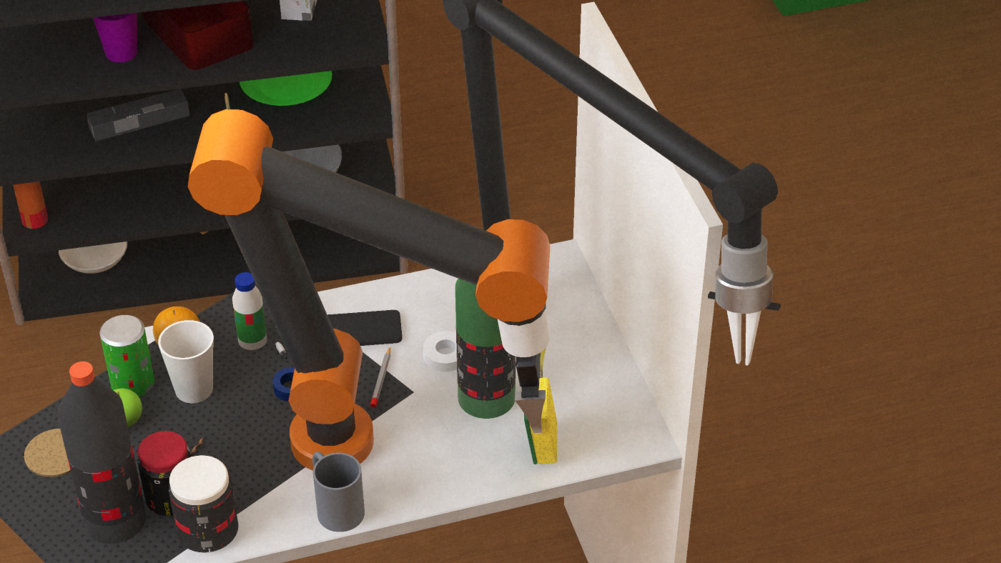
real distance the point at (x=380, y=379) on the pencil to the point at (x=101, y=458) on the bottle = 0.5 metres.
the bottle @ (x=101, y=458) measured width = 0.09 metres.
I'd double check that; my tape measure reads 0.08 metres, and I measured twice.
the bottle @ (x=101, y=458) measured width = 0.08 metres.
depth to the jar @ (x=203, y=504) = 2.39 metres.
